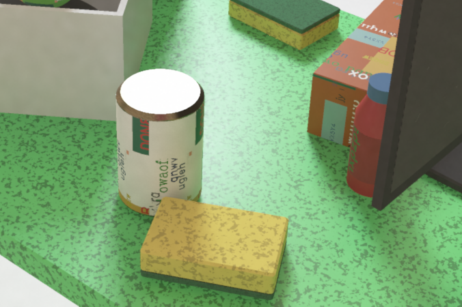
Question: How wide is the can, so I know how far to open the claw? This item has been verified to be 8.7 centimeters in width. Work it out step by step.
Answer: Physical size = 8.7 cm (given)
There's nothing to calculate: the width is 8.7 cm.
